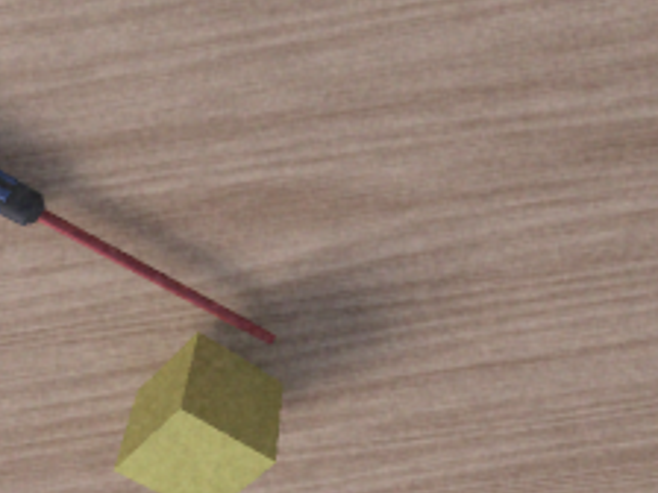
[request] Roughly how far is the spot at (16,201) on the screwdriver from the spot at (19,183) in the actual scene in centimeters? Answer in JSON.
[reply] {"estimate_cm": 0.6}
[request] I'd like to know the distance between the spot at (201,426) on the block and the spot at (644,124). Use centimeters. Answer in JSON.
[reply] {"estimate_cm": 16.3}
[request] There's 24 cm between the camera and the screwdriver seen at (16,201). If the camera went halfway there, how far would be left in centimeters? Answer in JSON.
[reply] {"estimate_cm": 12}
